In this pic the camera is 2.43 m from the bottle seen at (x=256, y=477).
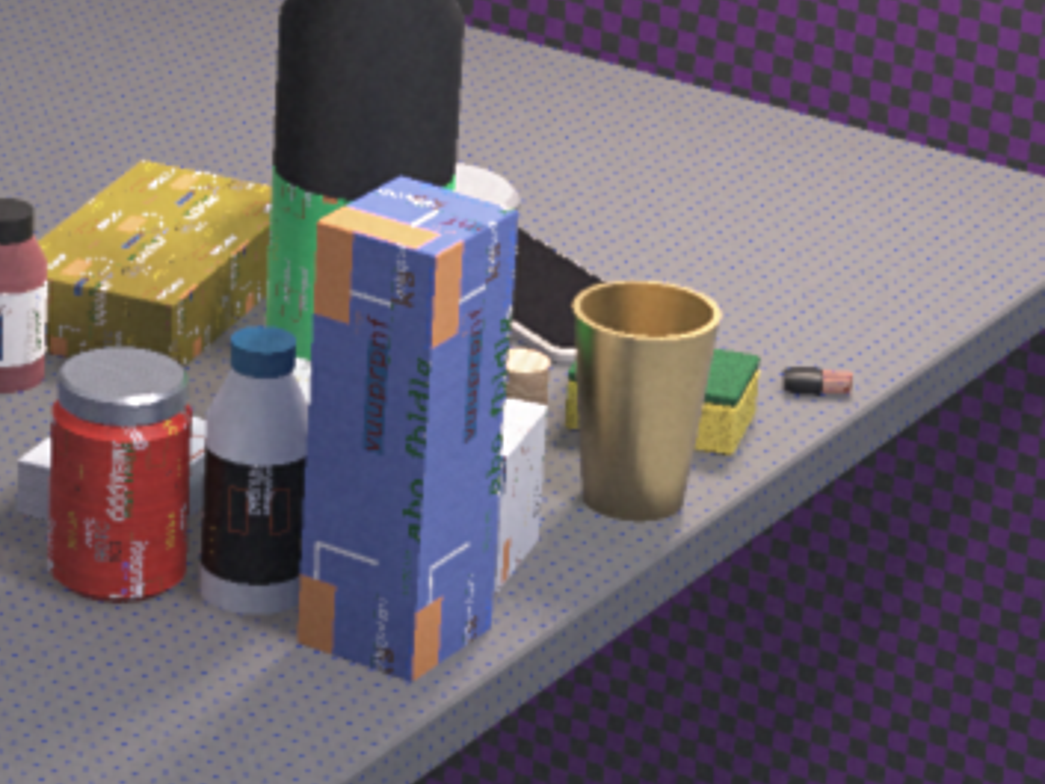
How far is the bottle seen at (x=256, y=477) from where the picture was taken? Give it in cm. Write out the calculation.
Depth ≈ 243.0 cm (as stated)
So the depth is 243.0 cm.
